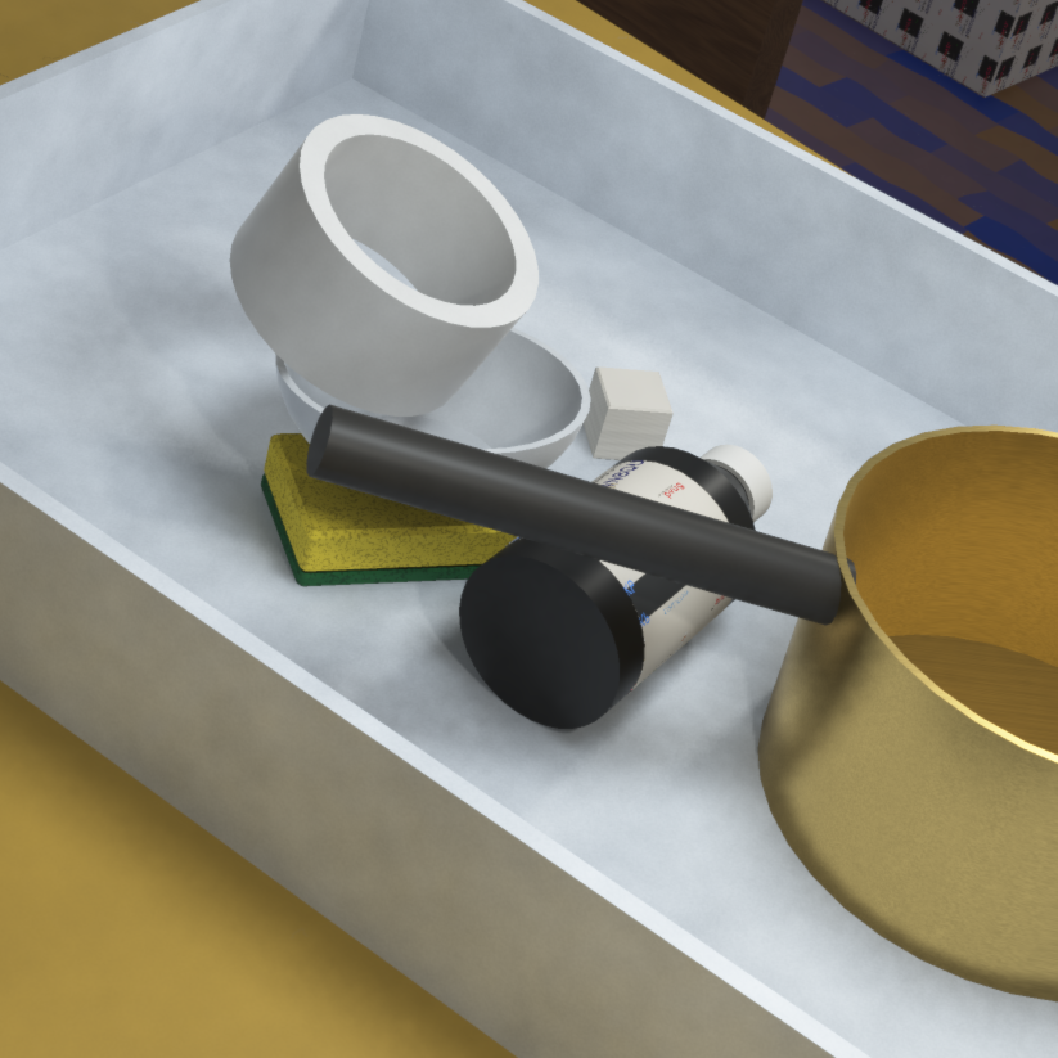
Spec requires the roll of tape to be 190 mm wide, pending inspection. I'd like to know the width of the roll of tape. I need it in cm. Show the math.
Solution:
Depth ≈ 86.9 cm
Edges: (276, 181), (489, 353)
Size in the image = √((489 - 276)² + (353 - 181)²) = 274 px
Focal length ≈ 2610 px
Actual size = depth × size in the image / focal length = 86.9 × 274 / 2610 = 9.1 cm
